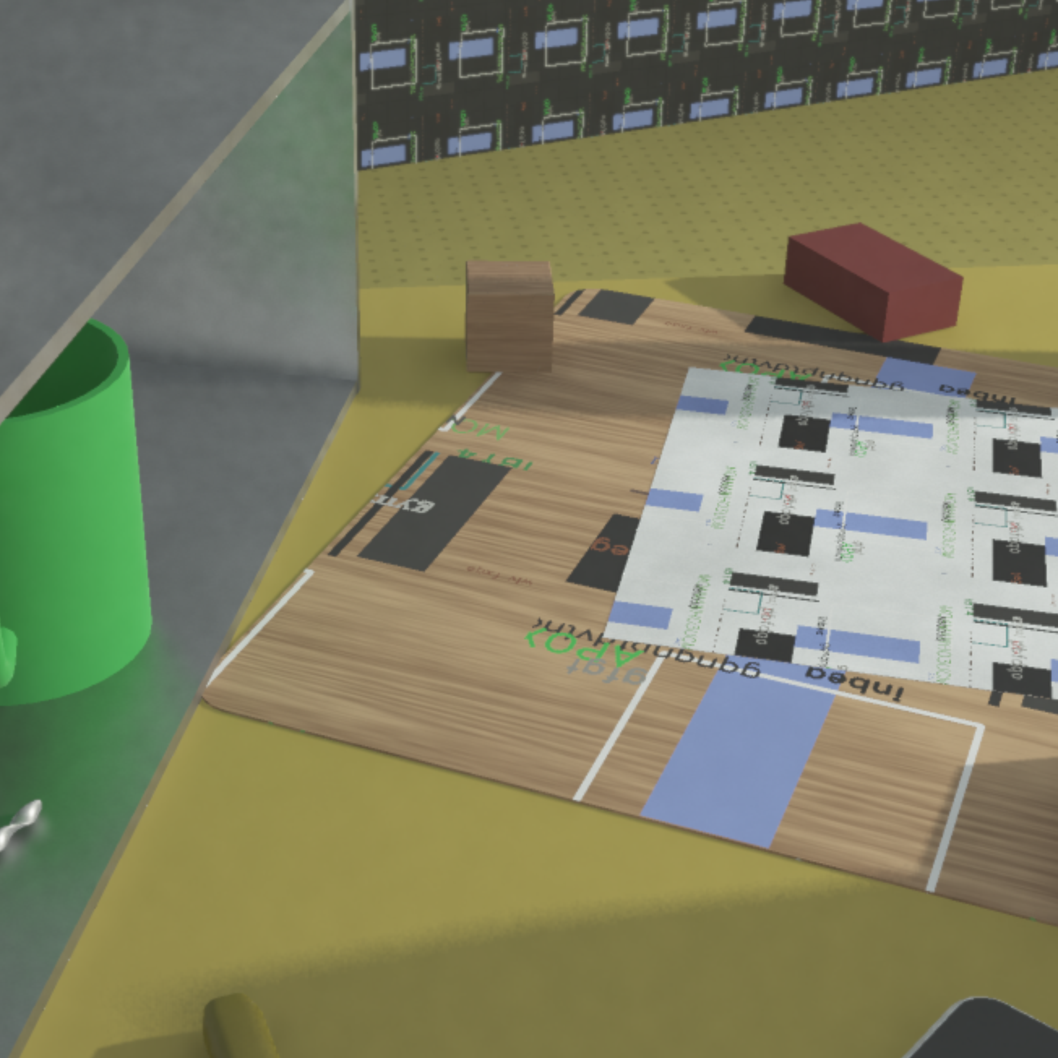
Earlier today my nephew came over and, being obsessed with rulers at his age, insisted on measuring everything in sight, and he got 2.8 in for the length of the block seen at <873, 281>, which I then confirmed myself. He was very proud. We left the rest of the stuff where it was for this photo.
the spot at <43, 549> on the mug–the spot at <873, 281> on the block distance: 14 in
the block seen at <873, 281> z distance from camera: 27.8 in
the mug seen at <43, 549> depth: 18.6 in
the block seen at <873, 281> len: 2.8 in
